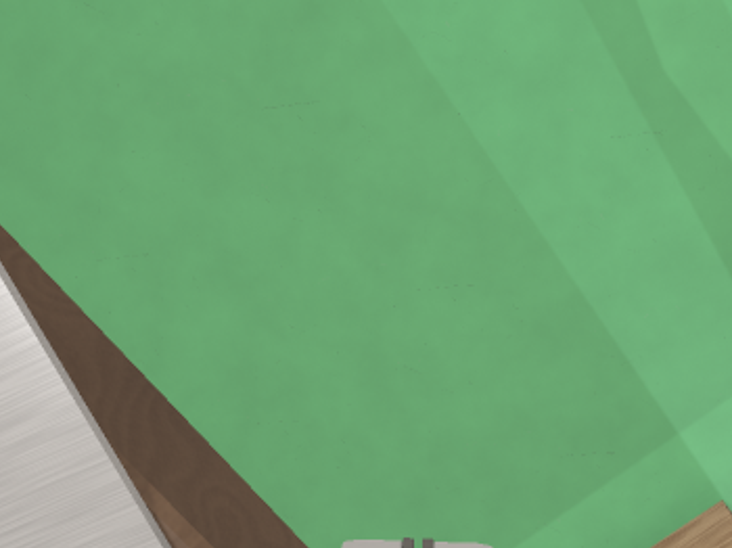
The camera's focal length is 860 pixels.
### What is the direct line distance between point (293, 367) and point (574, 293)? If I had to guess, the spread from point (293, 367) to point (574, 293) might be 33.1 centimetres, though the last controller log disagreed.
Around 29.4 centimetres.

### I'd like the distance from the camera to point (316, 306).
Around 87.1 centimetres.

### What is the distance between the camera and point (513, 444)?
Around 88.2 centimetres.

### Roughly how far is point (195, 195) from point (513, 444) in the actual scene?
Around 40.9 centimetres.

